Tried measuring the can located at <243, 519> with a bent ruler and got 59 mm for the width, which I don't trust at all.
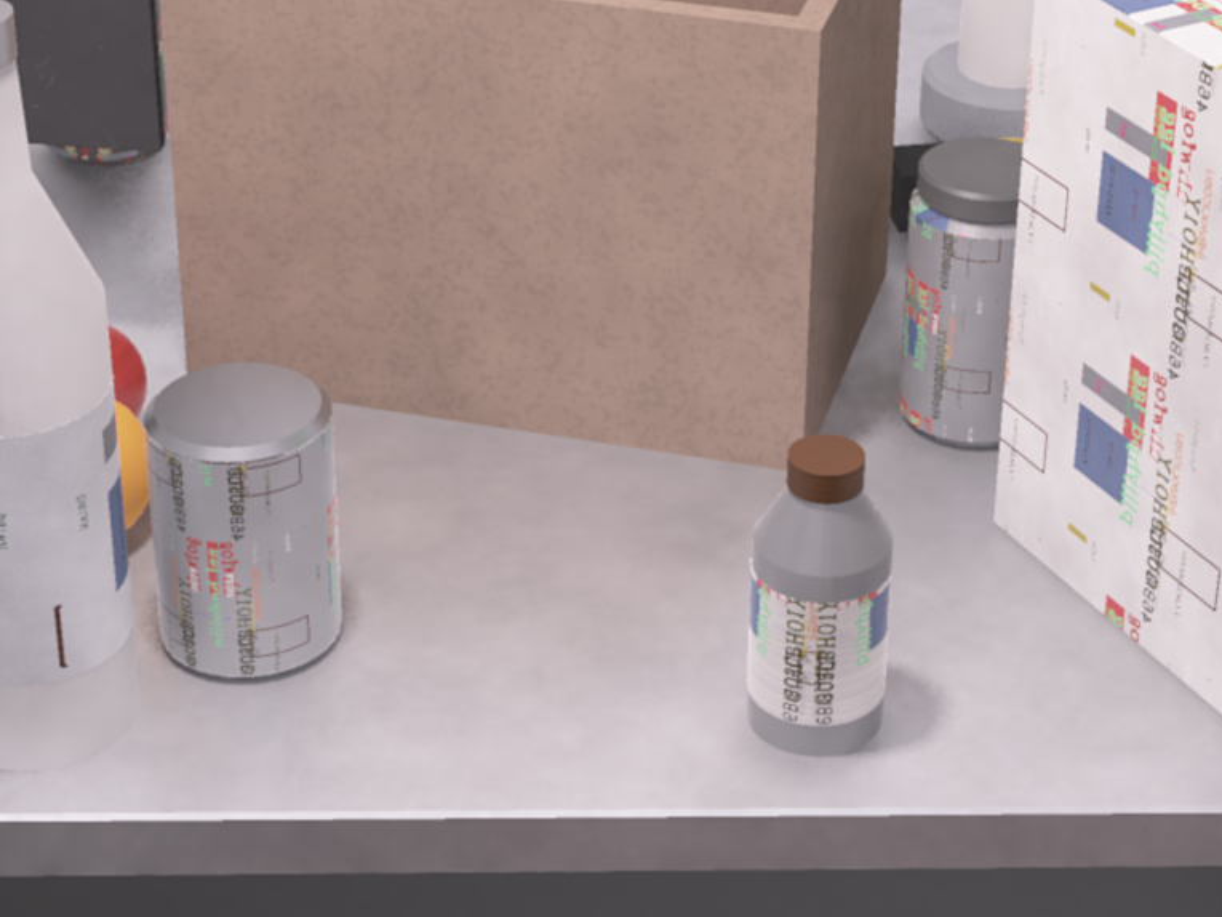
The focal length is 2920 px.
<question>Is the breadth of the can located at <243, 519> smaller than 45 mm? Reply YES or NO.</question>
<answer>NO</answer>
